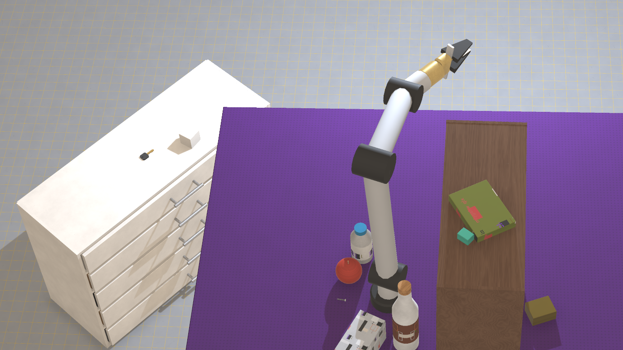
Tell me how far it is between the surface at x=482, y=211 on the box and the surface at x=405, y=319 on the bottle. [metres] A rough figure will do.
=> 0.4
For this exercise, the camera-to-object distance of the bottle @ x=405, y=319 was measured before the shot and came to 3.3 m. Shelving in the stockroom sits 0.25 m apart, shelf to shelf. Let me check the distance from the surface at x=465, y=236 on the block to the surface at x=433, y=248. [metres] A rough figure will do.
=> 0.6
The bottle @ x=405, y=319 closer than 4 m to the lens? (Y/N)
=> Y
